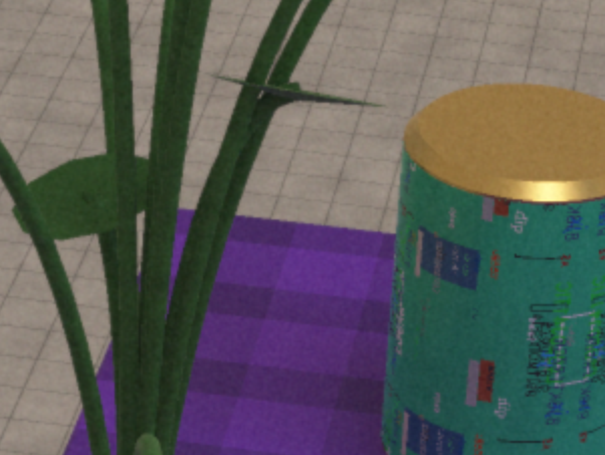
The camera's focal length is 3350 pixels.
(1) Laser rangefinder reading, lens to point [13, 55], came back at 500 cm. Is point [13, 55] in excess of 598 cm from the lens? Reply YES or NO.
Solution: NO
